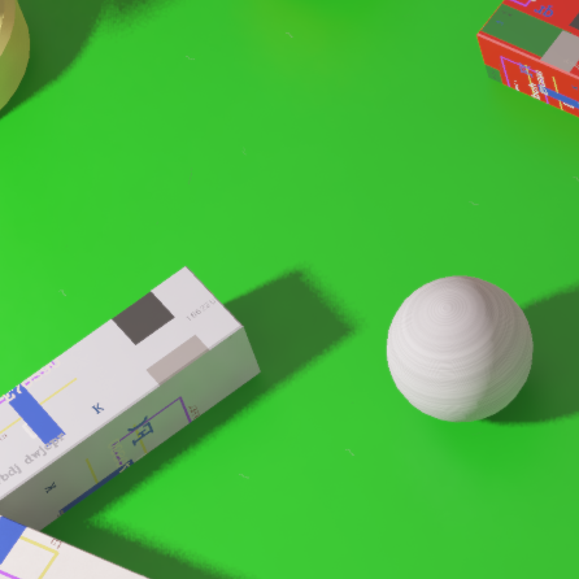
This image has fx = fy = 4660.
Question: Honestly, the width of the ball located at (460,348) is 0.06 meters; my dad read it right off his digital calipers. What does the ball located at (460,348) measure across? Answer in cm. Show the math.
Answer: Actual size ≈ 6.0 cm, as given
No estimate is needed, so the answer is 6.0 cm.
